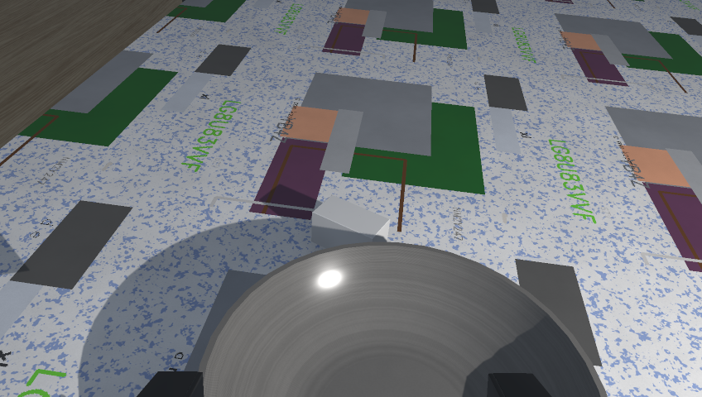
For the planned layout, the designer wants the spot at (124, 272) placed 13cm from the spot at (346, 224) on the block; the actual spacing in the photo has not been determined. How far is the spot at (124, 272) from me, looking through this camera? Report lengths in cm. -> Close to 32cm.
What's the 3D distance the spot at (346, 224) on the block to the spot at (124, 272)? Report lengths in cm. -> approx 14cm
